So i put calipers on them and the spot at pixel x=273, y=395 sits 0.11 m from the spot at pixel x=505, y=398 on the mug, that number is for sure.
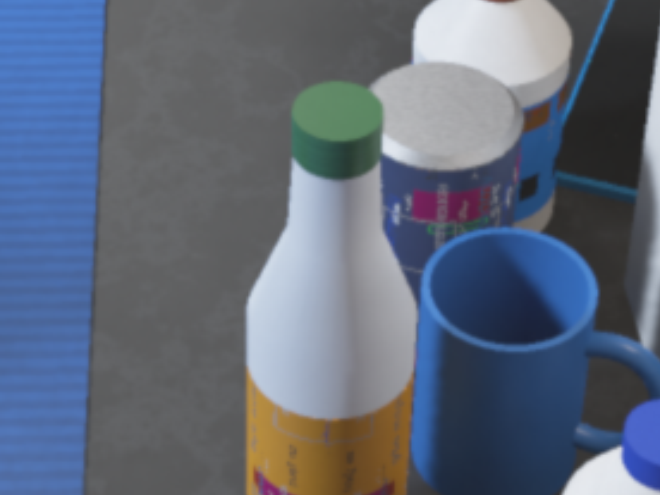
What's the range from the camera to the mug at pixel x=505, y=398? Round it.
around 0.88 m
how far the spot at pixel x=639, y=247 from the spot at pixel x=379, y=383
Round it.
around 0.22 m
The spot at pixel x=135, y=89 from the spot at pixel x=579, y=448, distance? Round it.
around 0.31 m
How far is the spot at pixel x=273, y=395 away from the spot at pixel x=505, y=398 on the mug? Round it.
0.11 m
